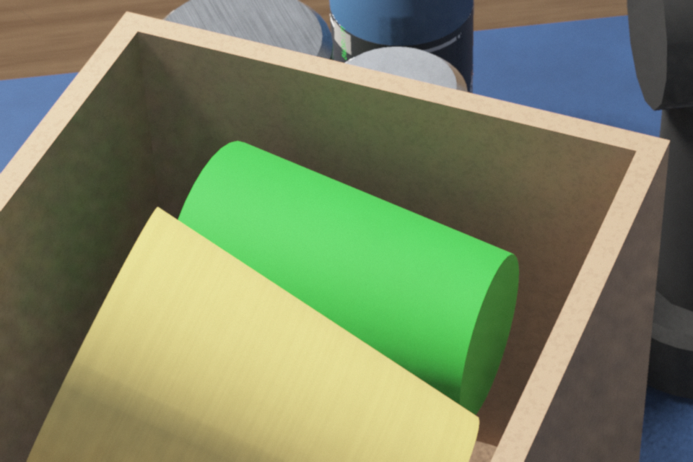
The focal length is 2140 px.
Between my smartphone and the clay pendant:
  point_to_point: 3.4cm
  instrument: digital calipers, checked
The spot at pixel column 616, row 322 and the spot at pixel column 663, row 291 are 15.1cm apart.
